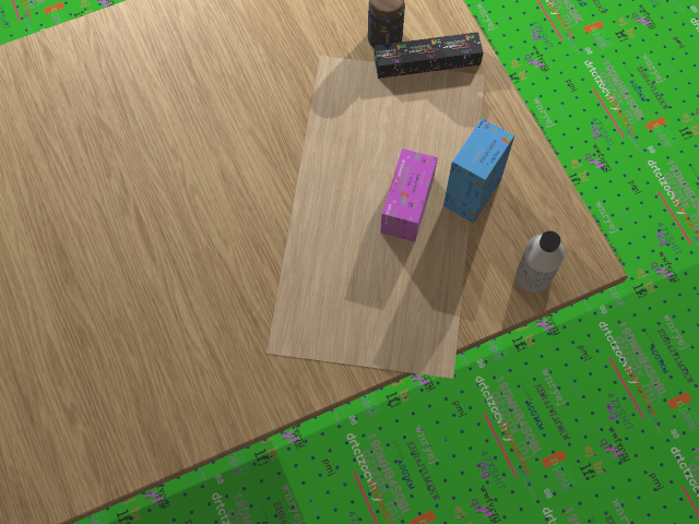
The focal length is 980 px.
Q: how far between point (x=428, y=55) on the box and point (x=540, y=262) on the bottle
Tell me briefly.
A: Close to 1.5 ft.
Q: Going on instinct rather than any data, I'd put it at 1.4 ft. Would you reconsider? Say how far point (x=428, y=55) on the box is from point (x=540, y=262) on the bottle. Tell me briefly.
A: 1.5 ft or so.
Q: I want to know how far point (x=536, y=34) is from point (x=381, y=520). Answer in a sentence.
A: They're about 4.6 ft apart.
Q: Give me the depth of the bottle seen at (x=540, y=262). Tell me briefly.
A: 4.9 ft or so.
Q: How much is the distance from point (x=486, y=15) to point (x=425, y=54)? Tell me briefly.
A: Close to 3.7 ft.
